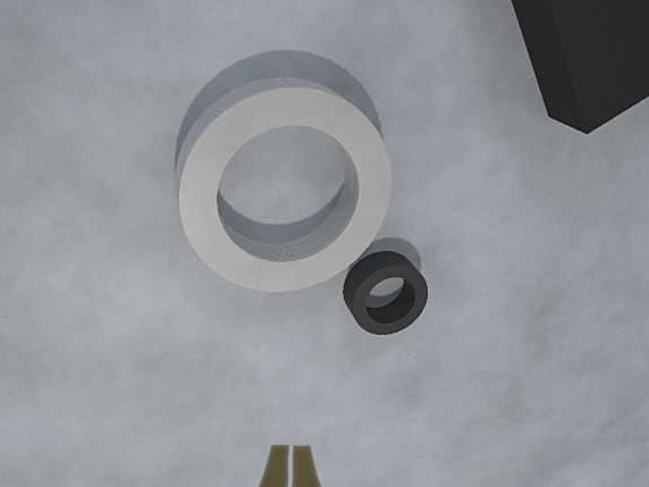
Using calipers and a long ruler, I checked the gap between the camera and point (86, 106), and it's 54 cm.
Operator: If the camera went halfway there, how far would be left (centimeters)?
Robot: 27 cm
